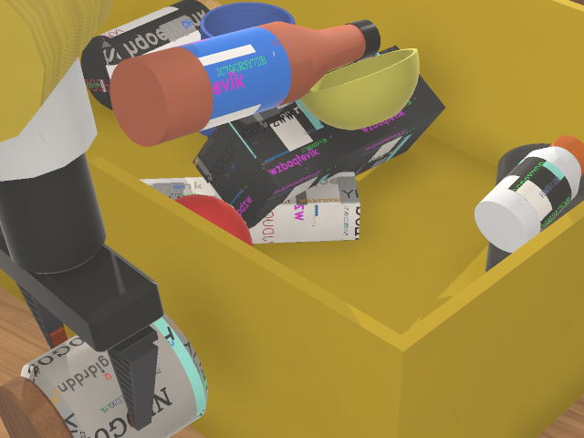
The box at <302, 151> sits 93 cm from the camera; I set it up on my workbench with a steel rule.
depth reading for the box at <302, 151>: 93 cm
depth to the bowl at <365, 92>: 89 cm
